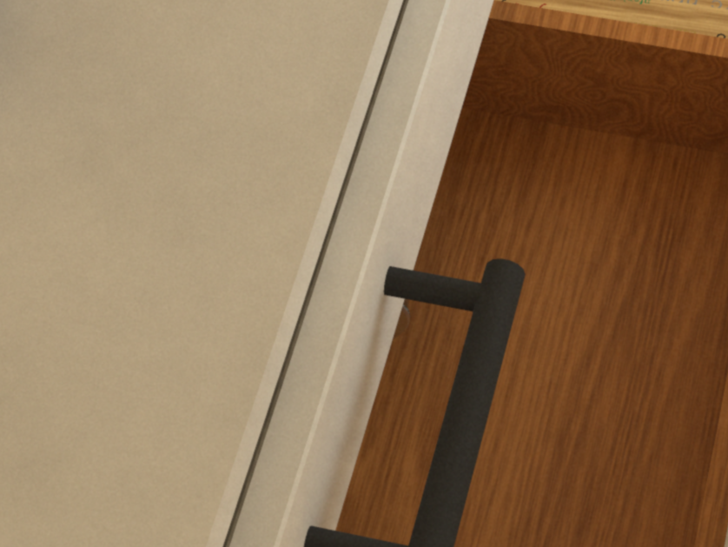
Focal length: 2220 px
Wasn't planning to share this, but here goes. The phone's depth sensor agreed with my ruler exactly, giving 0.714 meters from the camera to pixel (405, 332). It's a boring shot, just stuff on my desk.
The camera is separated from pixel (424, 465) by 0.686 meters.
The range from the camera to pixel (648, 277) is 0.722 meters.
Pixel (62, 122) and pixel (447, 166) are 0.213 meters apart.
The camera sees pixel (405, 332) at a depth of 0.714 meters.
